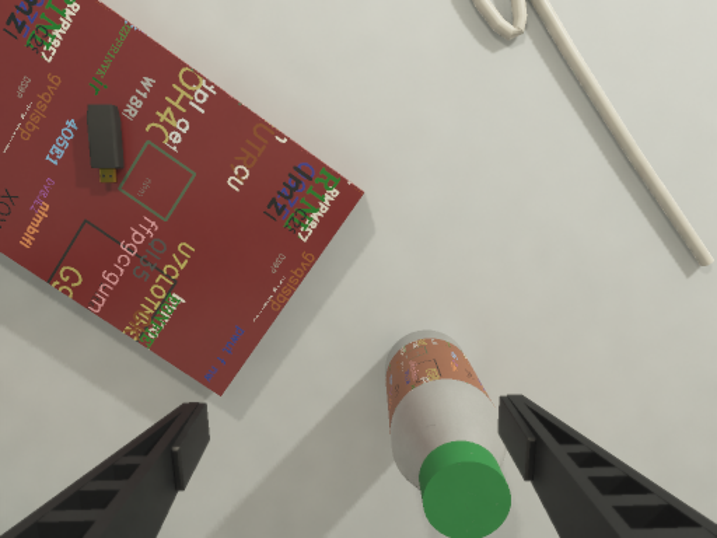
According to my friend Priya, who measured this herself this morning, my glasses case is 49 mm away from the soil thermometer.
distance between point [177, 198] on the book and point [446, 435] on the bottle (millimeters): 169
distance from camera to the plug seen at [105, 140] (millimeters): 226
